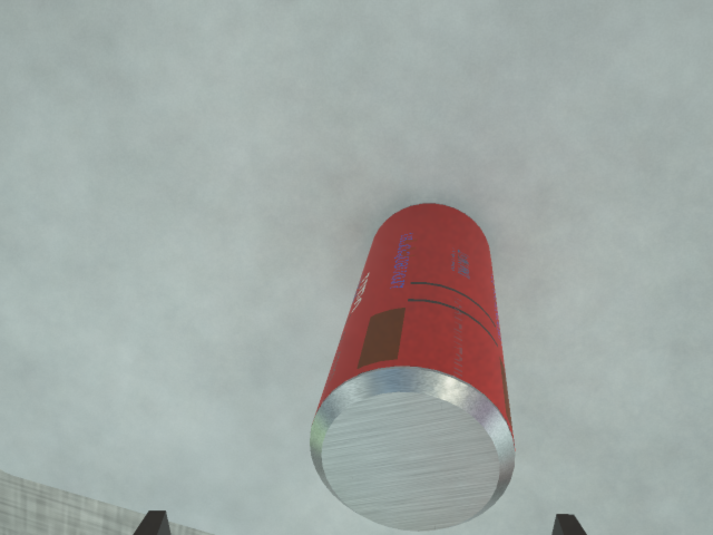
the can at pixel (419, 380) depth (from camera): 14.6 centimetres
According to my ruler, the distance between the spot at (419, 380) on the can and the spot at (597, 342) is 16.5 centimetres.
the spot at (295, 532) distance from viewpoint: 36 centimetres
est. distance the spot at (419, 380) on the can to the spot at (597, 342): 16.5 centimetres
